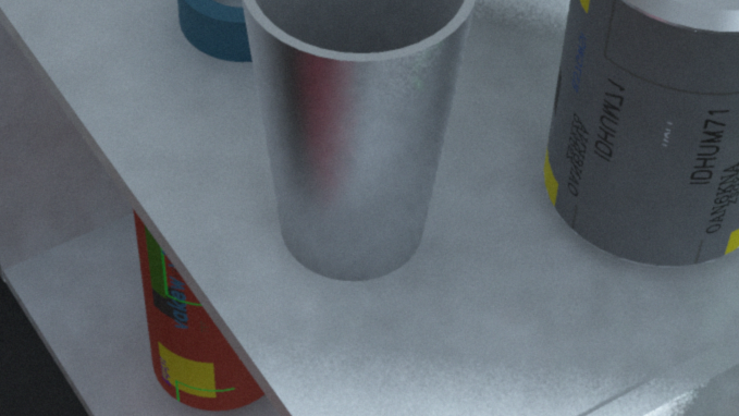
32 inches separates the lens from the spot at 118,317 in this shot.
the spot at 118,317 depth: 32 inches
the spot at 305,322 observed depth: 21 inches
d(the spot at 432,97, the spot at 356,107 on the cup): 1 inch
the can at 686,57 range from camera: 18 inches
